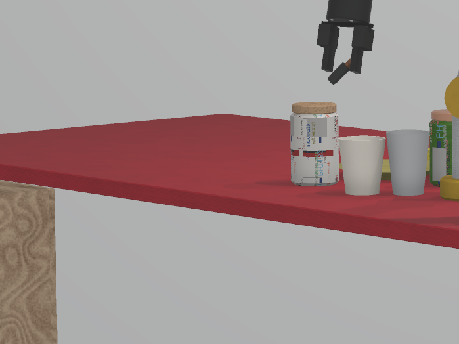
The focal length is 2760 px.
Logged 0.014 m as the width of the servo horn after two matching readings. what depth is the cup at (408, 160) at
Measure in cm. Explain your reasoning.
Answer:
True size ≈ 6.2 cm
Endpoints: (389, 162), (426, 162)
Size in the image = 426 − 389 = 37 px
Depth = focal length × true size ÷ size in the image = 2760 × 6.2 ÷ 37 = 462.5 cm
